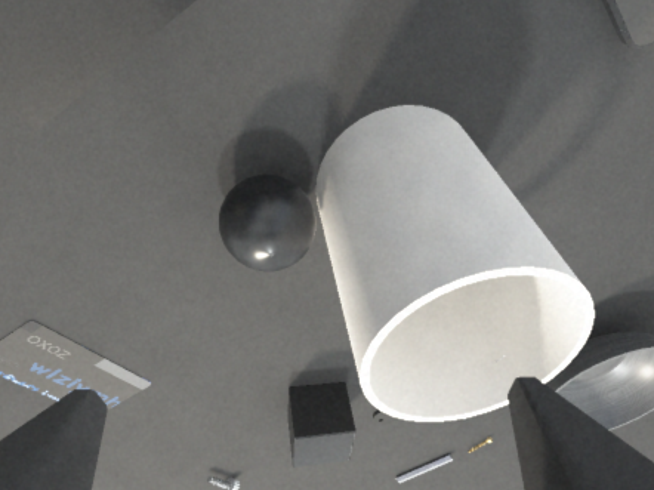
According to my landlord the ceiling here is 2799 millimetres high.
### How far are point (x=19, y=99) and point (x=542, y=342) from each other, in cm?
19.3

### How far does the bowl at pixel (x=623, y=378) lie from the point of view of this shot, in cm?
39.6

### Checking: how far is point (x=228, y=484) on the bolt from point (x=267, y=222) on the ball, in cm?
31.2

